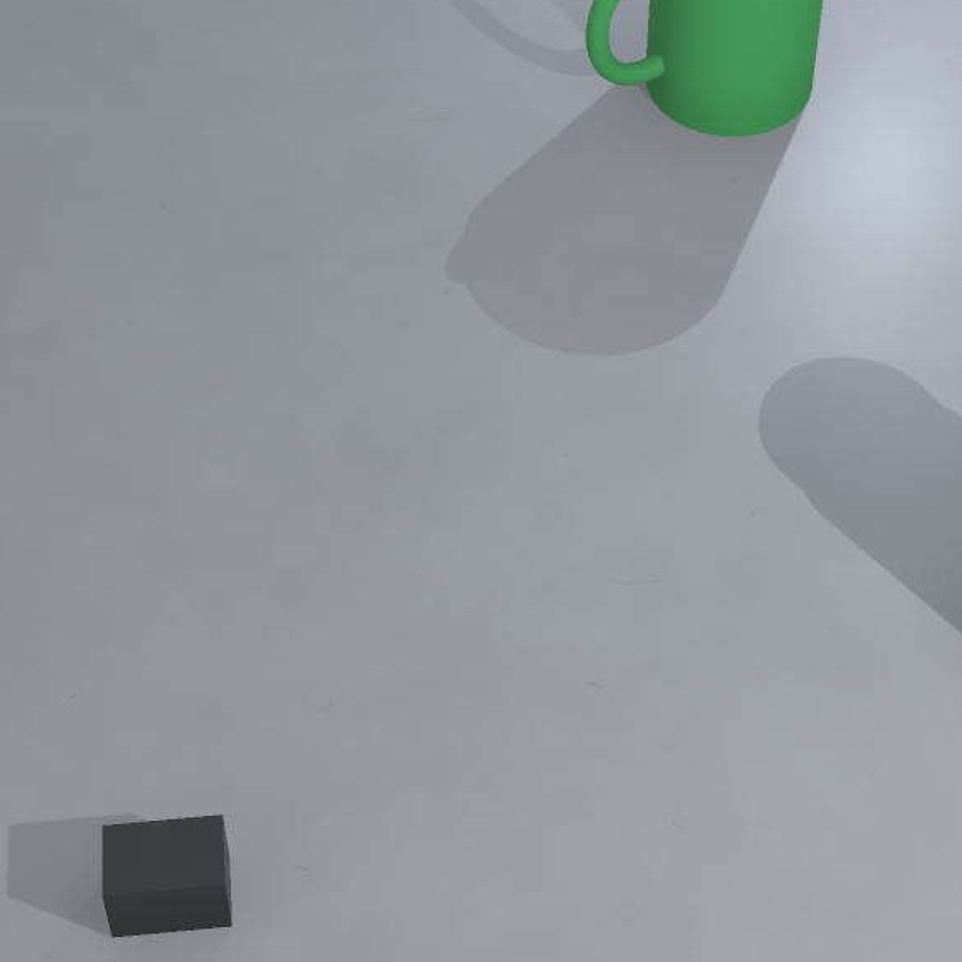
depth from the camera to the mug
Depth: 1.07 m.
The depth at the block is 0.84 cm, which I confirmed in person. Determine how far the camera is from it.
Roughly 0.84 m. The 0.84 cm figure must have the wrong number or unit.
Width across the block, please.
Around 0.04 m across.
